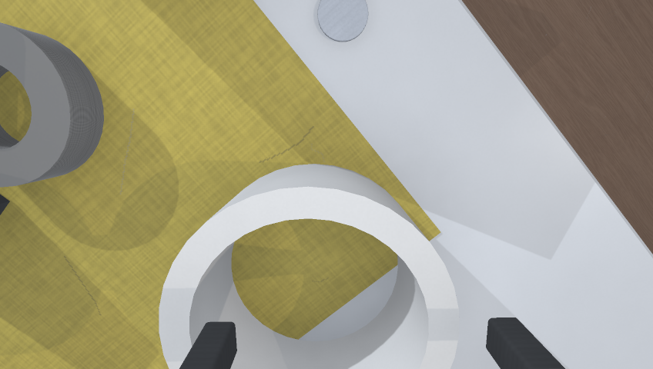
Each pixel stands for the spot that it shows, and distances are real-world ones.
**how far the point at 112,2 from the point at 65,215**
A straight line from the point at 112,2 to the point at 65,215 would be 0.092 m long.

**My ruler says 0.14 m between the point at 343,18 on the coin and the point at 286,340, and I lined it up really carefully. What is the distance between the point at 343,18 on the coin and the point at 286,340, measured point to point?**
Between the point at 343,18 on the coin and the point at 286,340, the distance is 0.14 m.

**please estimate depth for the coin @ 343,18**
The camera depth at the coin @ 343,18 is 0.13 m.

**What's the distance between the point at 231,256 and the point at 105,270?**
The 3D distance between the point at 231,256 and the point at 105,270 comes to 0.057 m.

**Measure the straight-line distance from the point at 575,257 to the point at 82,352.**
The direct distance between the point at 575,257 and the point at 82,352 works out to 0.231 m.

